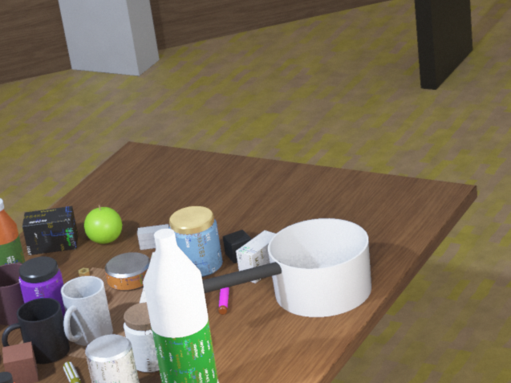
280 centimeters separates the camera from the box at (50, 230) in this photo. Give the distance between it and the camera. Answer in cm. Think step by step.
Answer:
Distance from the camera ≈ 280.0 cm (as stated)
No estimate is needed, so the answer is 280.0 cm.
